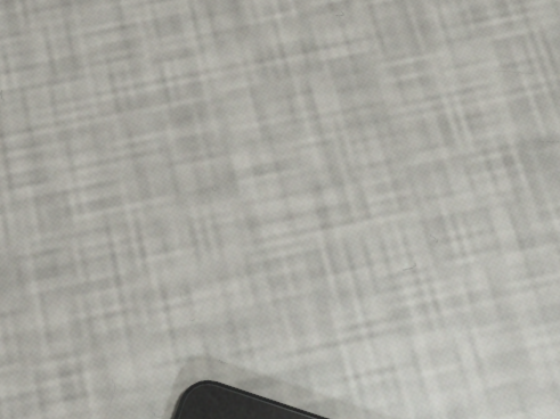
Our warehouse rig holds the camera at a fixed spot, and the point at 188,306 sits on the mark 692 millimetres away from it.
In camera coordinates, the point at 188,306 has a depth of 692 millimetres.
